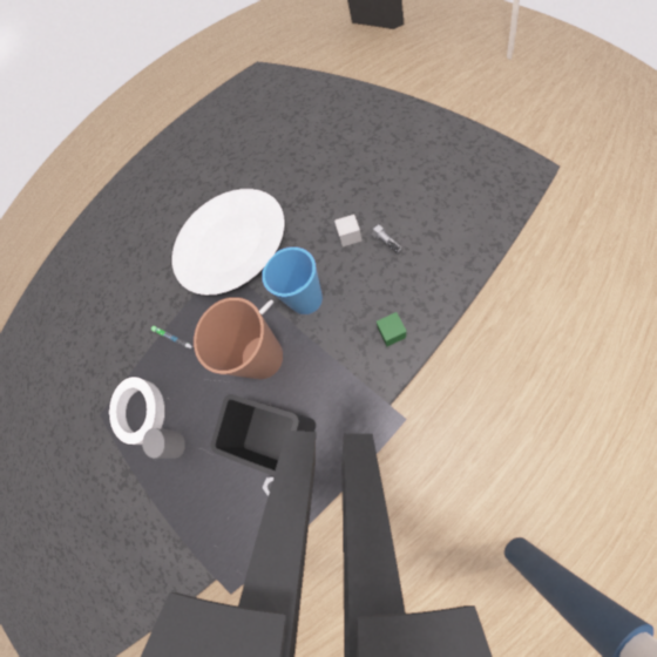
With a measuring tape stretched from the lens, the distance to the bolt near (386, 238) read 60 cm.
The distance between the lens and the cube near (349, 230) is 60 cm.
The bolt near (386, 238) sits 60 cm from the camera.
